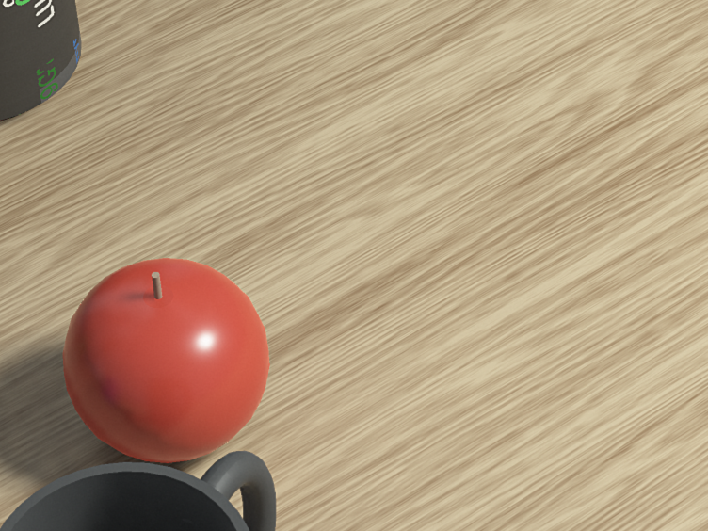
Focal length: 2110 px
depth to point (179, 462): 70 cm
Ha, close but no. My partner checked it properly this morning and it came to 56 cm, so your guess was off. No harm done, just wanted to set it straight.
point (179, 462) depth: 56 cm
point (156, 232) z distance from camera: 62 cm
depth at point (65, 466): 56 cm
